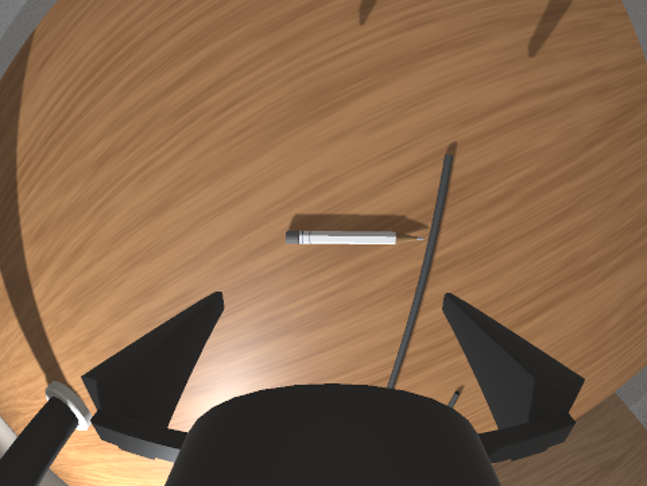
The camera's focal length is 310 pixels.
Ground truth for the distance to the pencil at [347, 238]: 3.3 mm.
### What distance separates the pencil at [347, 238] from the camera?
Roughly 217 mm. The 3.3 mm figure must have the wrong number or unit.

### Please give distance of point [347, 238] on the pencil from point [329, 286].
45 mm.

